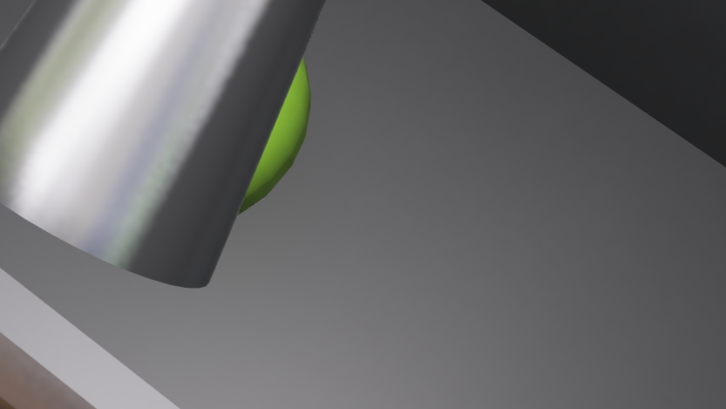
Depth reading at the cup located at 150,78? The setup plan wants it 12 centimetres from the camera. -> It's about 32.5 centimetres away.
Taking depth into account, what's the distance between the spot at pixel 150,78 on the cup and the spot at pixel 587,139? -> Approximately 18.3 centimetres.
